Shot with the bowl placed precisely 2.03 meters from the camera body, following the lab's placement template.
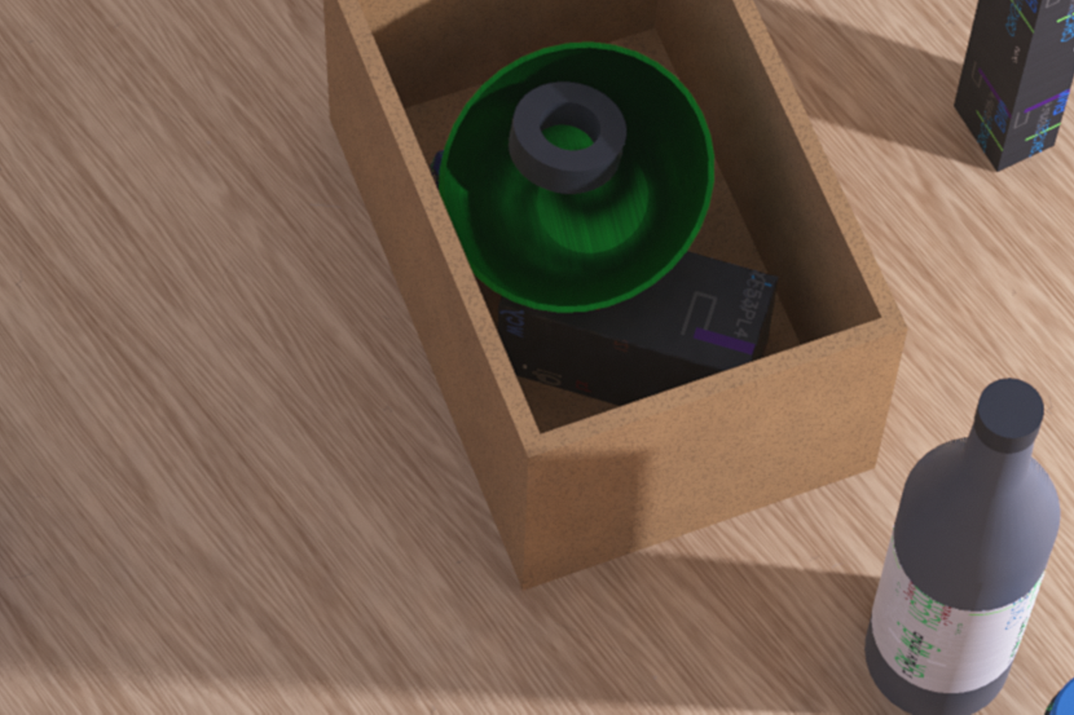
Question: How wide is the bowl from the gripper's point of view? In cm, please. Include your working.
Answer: Distance: about 203.0 cm (given)
Edges: (454, 228), (705, 123)
Size in pixels = sqrt((705 - 454)^2 + (228 - 123)^2) = 272 px
Focal length: about 3940 px
True size = distance * size in pixels / focal length = 203.0 * 272 / 3940 = 14.0 cm
